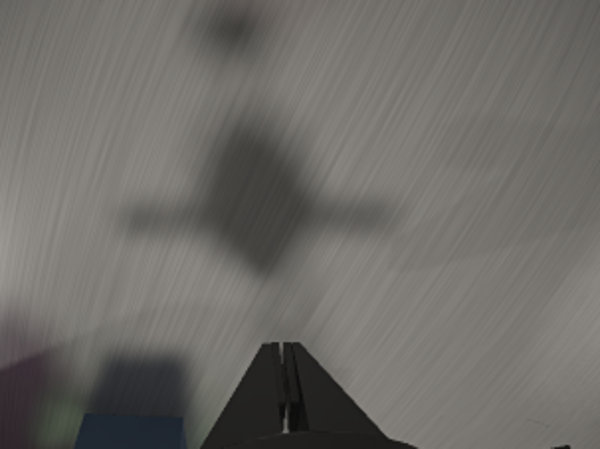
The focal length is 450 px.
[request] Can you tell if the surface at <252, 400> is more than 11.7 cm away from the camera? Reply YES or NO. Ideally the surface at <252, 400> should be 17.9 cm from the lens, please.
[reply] NO
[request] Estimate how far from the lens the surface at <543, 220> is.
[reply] 13.6 cm
